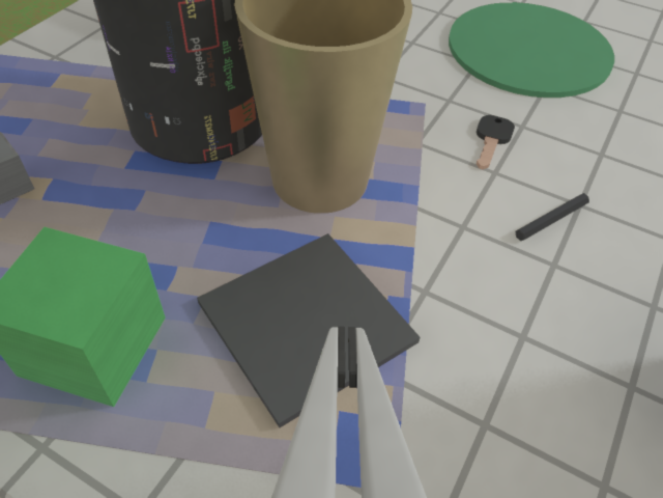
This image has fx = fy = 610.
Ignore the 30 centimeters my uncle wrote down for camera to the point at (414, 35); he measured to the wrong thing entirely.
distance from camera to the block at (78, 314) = 19.9 centimeters
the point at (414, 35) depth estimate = 39.3 centimeters
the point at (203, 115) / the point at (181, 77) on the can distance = 2.2 centimeters
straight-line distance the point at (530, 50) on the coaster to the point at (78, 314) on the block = 31 centimeters
